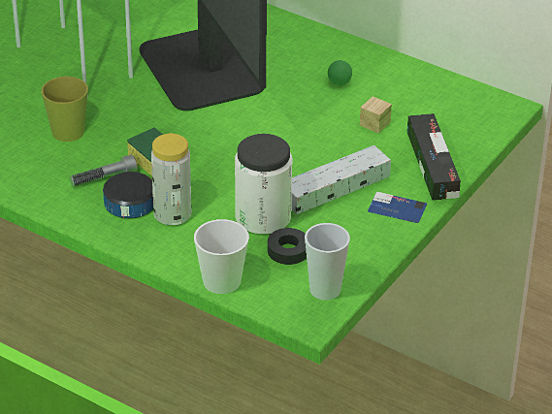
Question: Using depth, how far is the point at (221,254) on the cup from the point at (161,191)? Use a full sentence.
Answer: The point at (221,254) on the cup and the point at (161,191) are 0.2 m apart.

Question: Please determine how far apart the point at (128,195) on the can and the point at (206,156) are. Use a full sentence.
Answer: The direct distance between the point at (128,195) on the can and the point at (206,156) works out to 0.19 m.

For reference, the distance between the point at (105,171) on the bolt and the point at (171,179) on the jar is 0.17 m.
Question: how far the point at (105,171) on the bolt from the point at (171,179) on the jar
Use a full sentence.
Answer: Measured point to point, the point at (105,171) on the bolt and the point at (171,179) on the jar are 0.17 m apart.

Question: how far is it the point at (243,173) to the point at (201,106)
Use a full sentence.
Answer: From the point at (243,173) to the point at (201,106) it is 0.33 m.

